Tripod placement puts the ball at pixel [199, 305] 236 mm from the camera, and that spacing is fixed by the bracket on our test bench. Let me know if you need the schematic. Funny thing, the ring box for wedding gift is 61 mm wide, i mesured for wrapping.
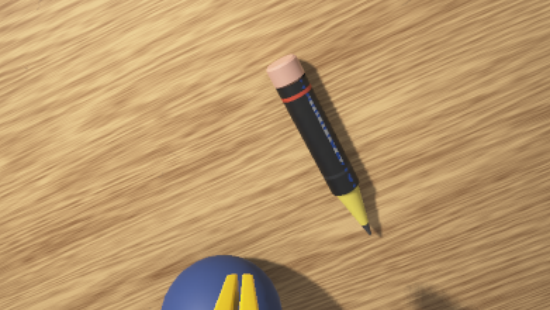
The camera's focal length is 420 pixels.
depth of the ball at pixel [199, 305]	236 mm
